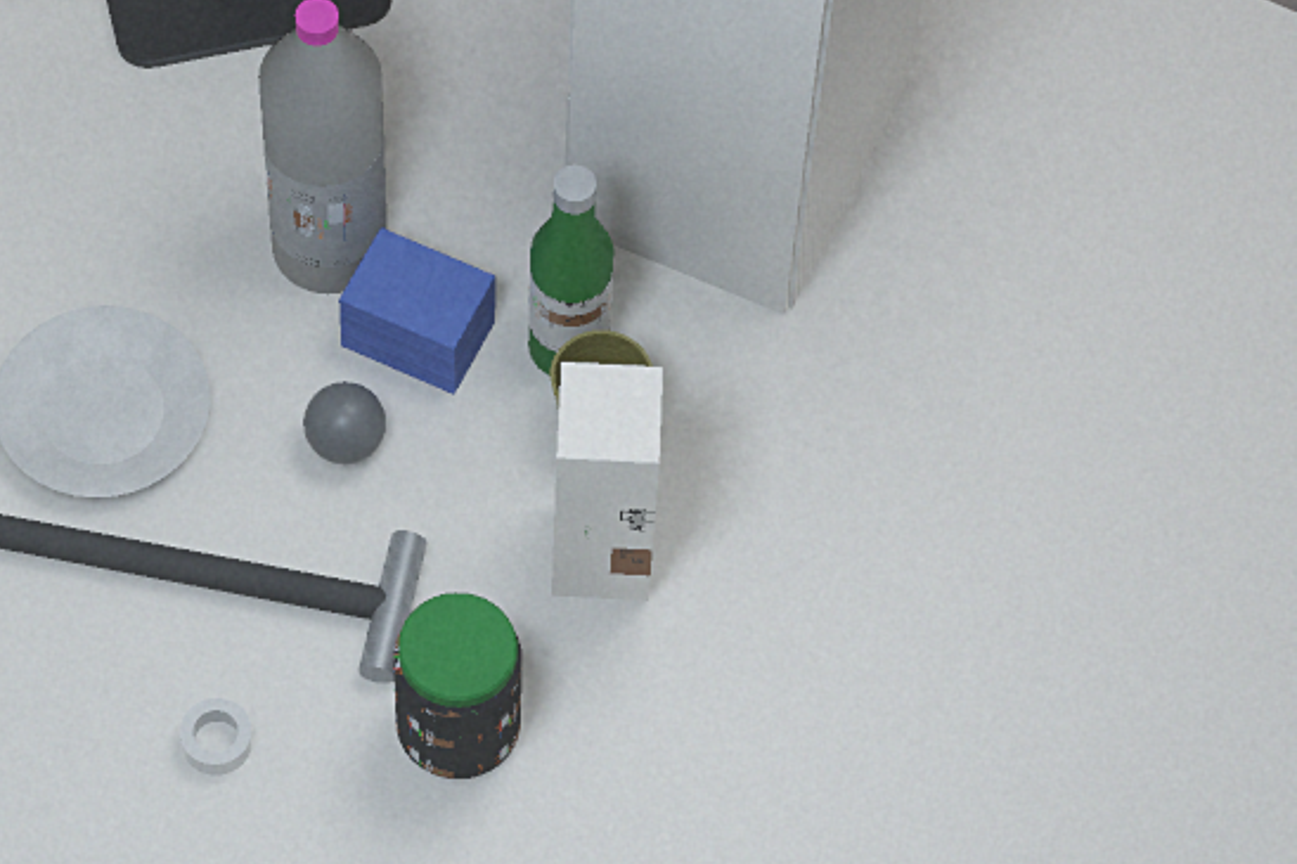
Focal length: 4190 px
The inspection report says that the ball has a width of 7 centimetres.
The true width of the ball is 7 centimetres.
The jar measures 10 centimetres across.
